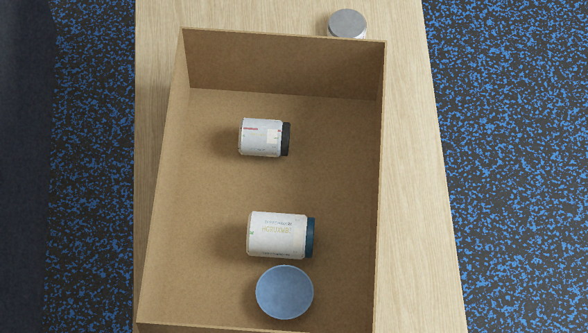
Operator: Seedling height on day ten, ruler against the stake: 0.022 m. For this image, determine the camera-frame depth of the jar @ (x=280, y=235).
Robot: Roughly 2.05 m from the viewpoint.
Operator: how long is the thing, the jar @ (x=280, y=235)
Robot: 0.12 m.
